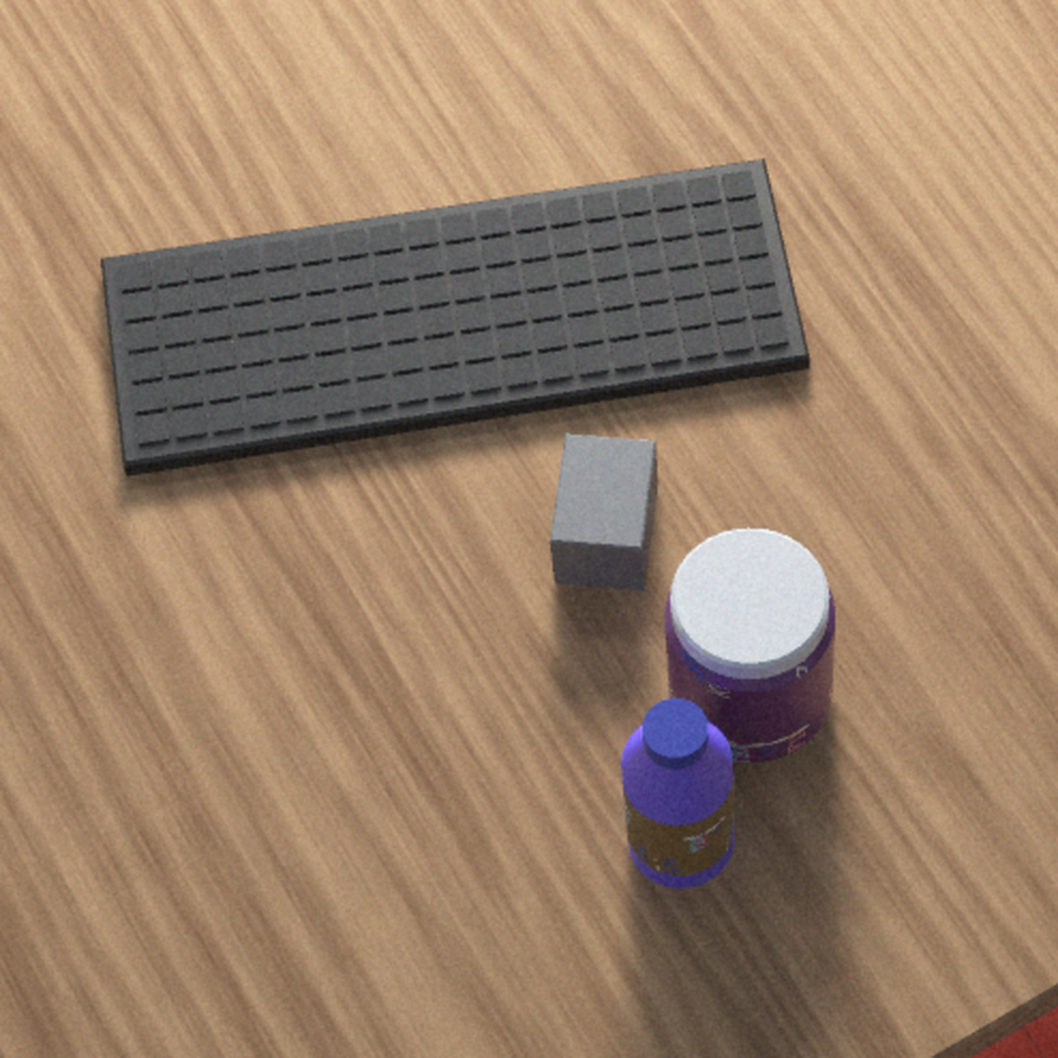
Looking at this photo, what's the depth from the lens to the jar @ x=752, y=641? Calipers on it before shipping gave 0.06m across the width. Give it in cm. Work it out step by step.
Real span = 6.0 cm (from the question)
Edge pixels: (667, 645), (834, 645)
Span in the image = 834 - 667 = 167 px
Focal length ≈ 3420 px
Distance = focal length × real span / span in the image = 3420 × 6.0 / 167 = 122.9 cm
